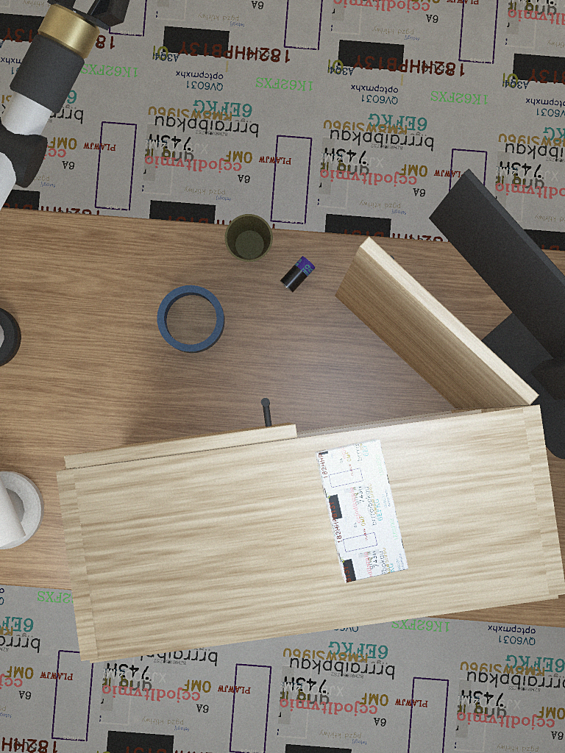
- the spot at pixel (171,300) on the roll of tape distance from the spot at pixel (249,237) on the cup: 15 centimeters
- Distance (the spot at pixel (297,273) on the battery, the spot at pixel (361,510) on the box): 71 centimeters
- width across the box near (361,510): 7 centimeters
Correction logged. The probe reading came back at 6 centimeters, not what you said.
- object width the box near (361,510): 6 centimeters
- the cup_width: 6 centimeters
